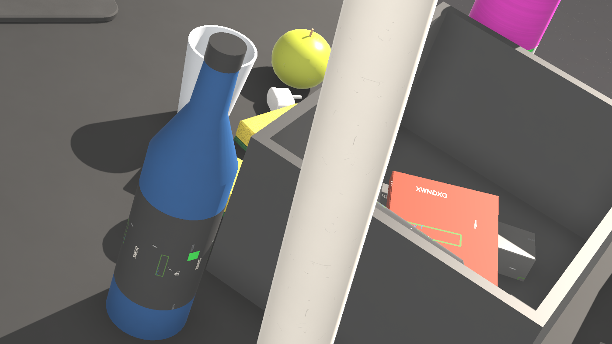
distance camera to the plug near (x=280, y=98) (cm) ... 135
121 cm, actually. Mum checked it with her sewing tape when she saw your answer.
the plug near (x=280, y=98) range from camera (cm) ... 121
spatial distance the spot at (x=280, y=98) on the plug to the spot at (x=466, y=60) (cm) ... 20
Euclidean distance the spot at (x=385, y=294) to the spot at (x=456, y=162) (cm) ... 36
